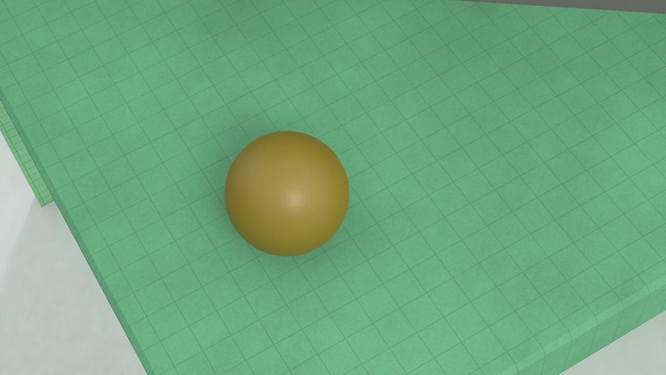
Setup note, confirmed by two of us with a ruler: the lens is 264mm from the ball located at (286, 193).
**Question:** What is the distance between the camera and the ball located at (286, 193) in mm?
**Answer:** 264mm

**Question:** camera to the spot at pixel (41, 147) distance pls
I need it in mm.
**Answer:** around 309mm

